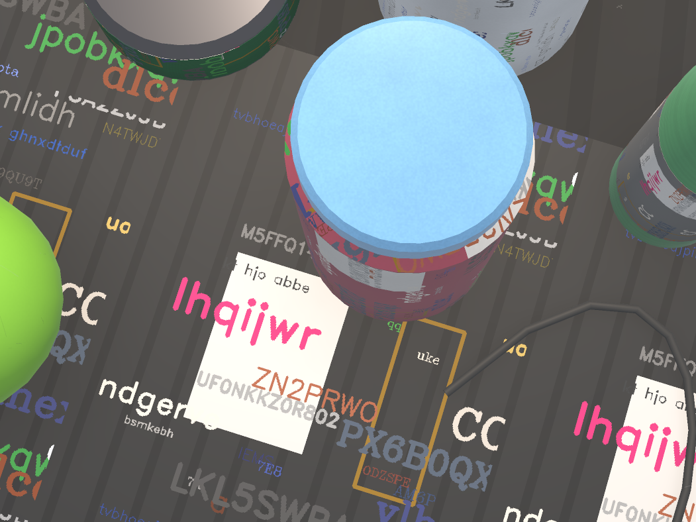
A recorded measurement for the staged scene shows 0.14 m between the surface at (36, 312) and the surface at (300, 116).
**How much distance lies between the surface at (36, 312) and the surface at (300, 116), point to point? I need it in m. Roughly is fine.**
0.14 m

